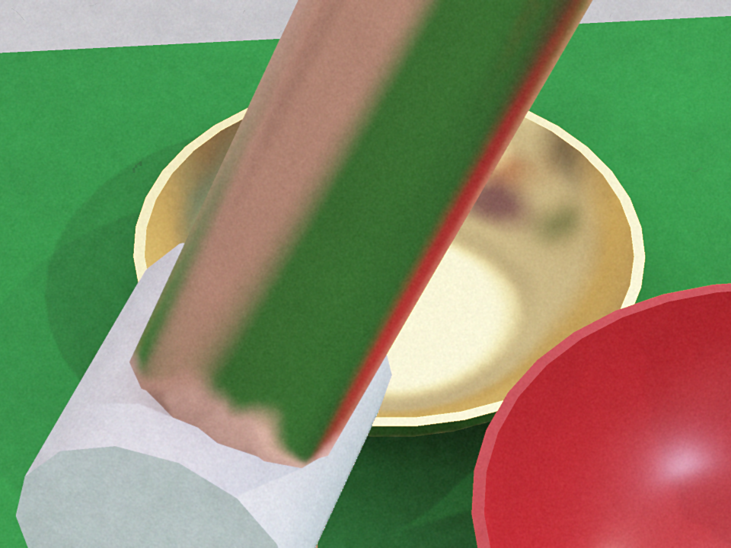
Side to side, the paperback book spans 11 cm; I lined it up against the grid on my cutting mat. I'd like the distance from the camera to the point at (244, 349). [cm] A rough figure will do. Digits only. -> 46
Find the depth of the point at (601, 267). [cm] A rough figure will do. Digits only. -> 77
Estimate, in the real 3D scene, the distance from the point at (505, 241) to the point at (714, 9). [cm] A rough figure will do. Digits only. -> 116
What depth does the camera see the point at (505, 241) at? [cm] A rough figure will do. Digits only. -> 79
